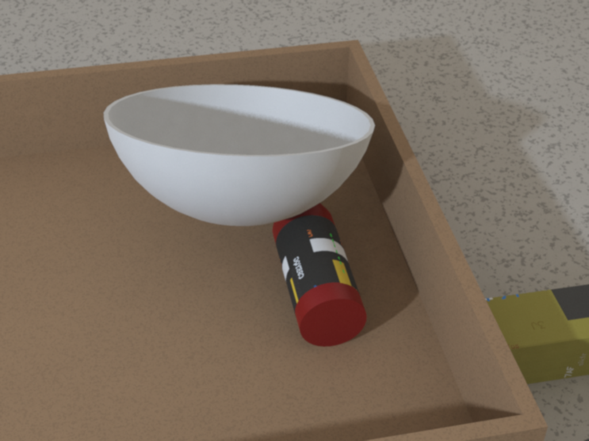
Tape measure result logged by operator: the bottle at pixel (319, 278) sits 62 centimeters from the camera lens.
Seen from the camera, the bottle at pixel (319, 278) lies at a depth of 62 centimeters.
